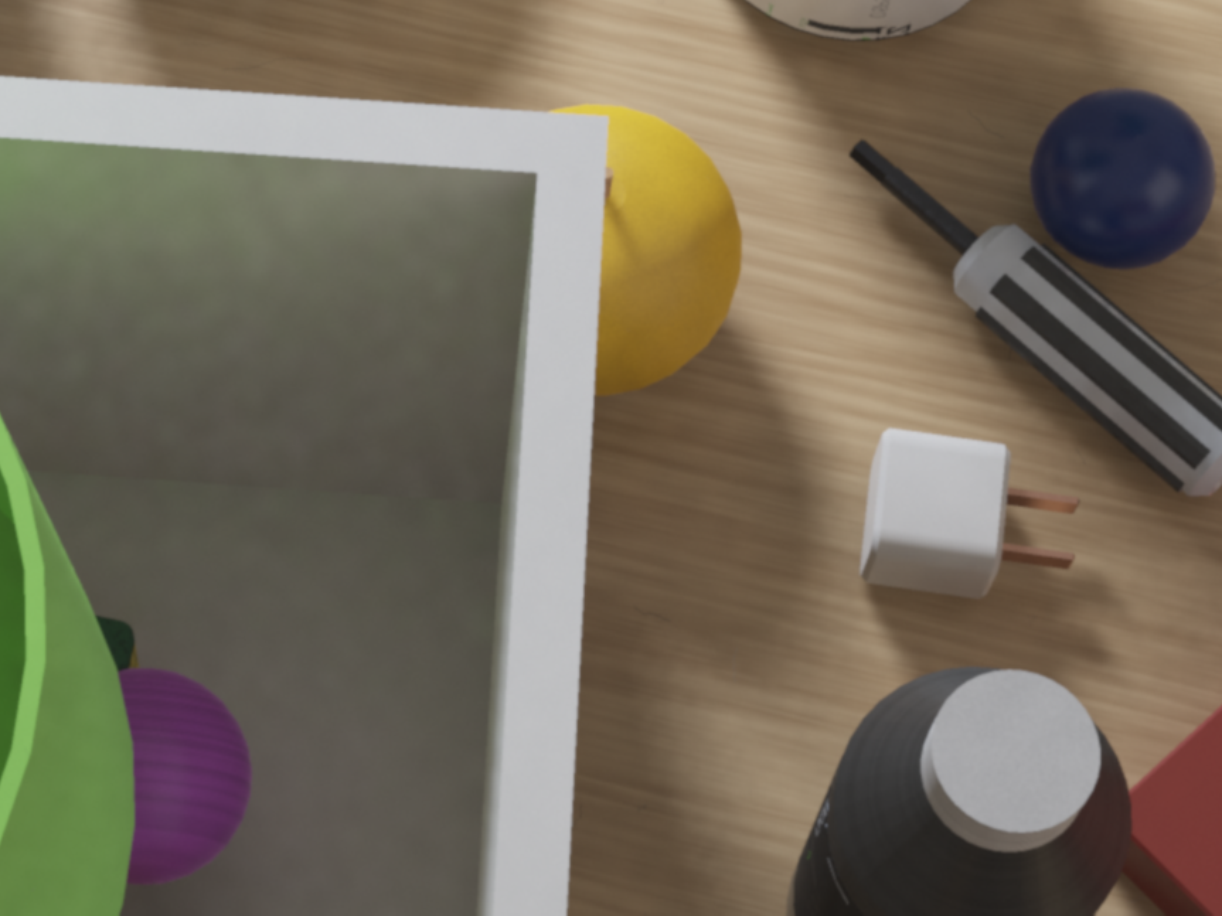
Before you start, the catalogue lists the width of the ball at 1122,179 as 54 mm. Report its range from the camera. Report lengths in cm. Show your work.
Physical size = 5.4 cm (from the question)
Endpoints: (1030, 179), (1214, 179)
Size in pixels = 1214 - 1030 = 184 px
Focal length ≈ 3810 px
Distance = focal length * physical size / size in pixels = 3810 * 5.4 / 184 = 111.8 cm
